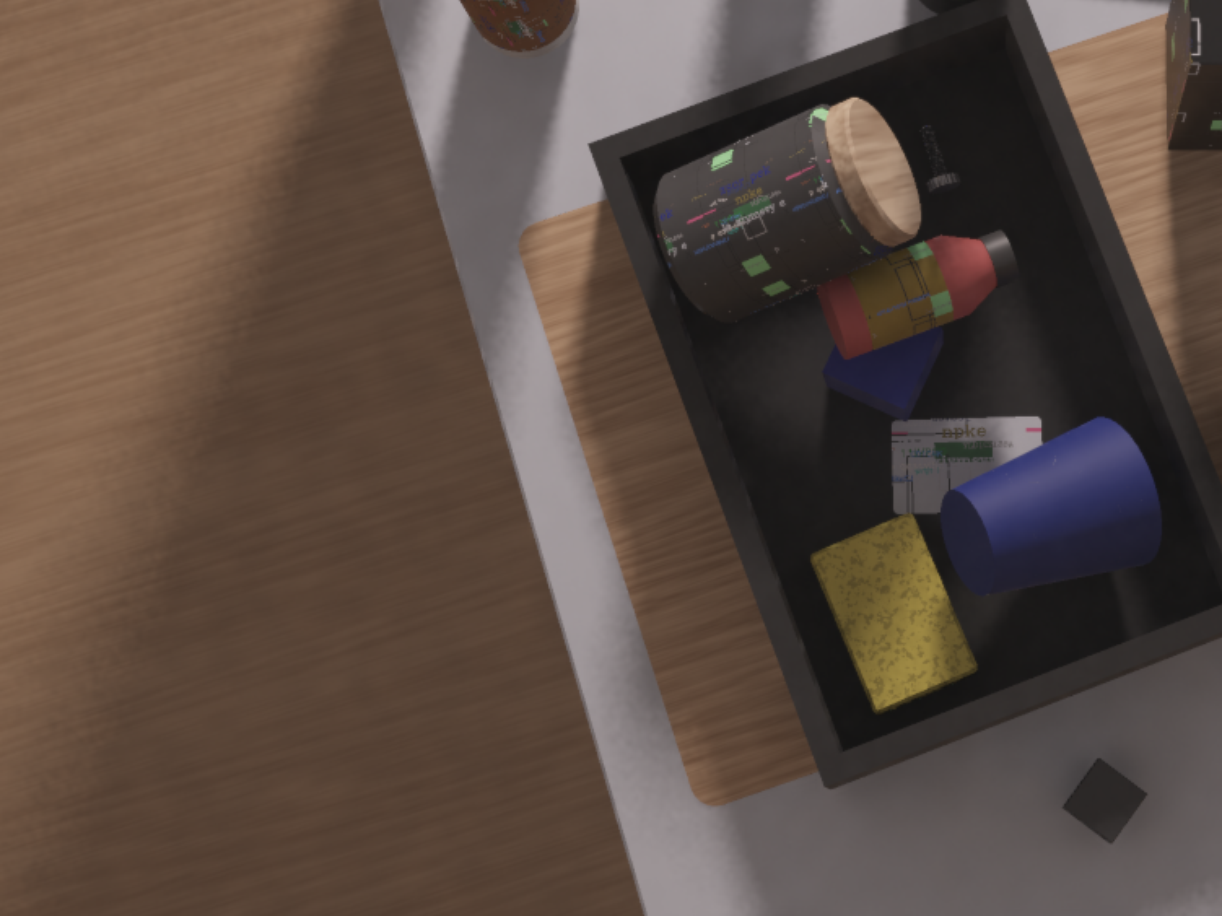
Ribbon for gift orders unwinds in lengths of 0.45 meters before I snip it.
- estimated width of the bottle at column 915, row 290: 0.04 meters.
